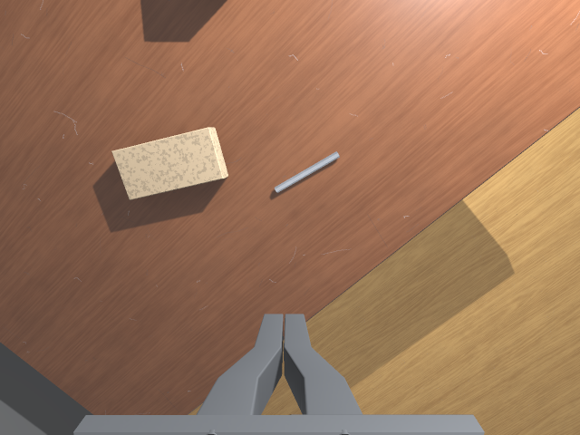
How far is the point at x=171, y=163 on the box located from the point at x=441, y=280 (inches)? 47.3 inches.
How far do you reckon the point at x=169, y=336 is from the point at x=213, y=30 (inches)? 14.1 inches.
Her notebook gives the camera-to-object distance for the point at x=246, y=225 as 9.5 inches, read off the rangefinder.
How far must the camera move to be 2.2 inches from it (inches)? 7.3 inches.
